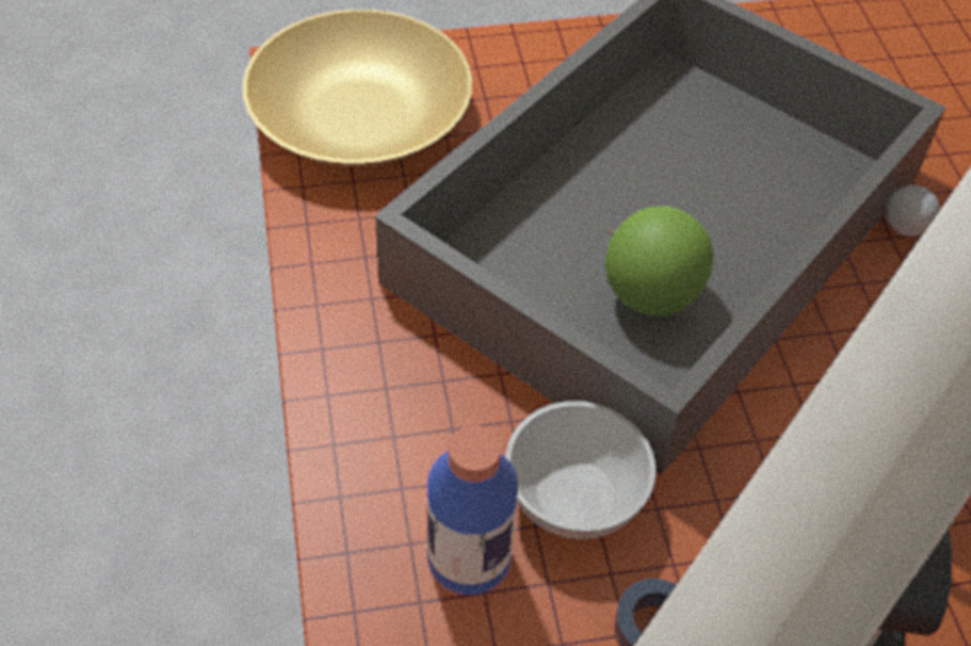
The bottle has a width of 5.1 cm.
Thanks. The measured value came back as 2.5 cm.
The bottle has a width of 2.5 cm.
